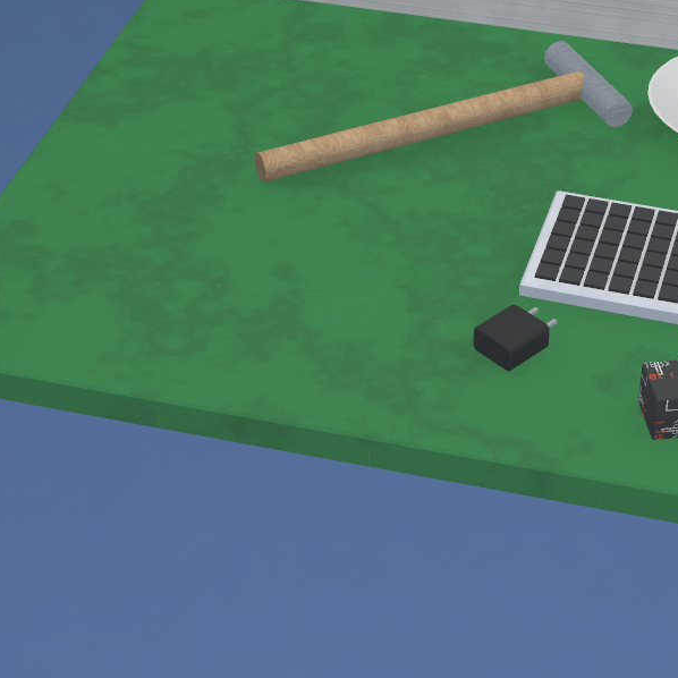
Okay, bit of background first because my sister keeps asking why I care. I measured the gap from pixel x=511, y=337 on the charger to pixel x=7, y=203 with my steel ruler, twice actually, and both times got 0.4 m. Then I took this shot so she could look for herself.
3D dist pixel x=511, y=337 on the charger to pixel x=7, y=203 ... 0.4 m.
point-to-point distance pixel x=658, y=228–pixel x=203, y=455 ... 0.9 m.
